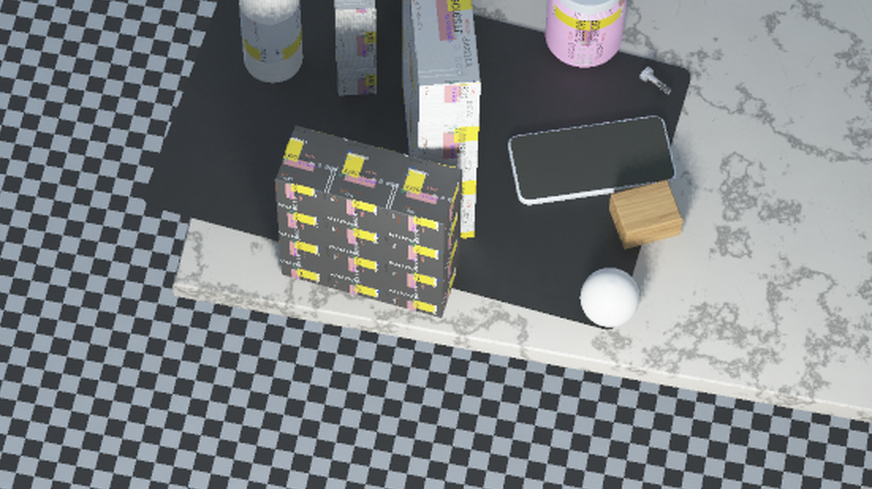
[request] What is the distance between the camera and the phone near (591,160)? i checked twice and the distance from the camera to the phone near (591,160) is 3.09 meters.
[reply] 3.09 meters.
